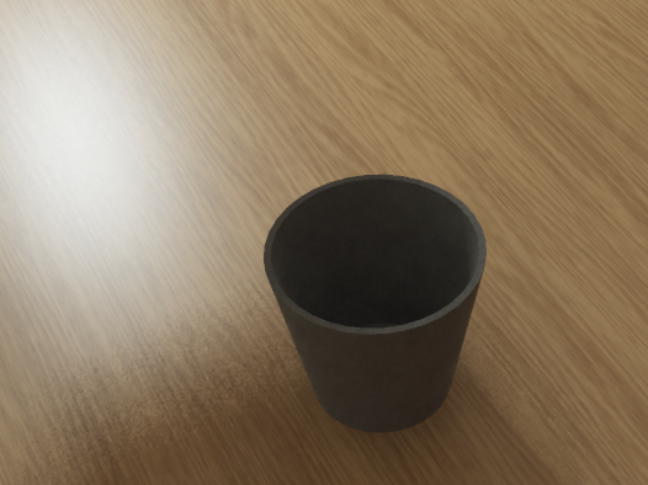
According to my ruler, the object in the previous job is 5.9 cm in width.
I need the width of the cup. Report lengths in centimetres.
8.4
